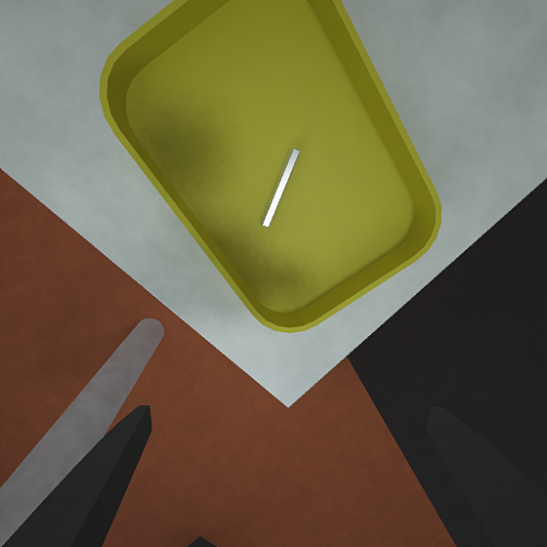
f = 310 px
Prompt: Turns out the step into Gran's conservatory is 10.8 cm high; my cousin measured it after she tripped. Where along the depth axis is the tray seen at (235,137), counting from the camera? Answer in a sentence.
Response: Its depth is about 24.4 cm.

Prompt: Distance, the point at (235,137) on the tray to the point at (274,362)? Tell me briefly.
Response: Estimated: 20.2 cm.

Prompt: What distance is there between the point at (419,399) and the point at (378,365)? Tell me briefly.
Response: Straight line: 15.9 cm.

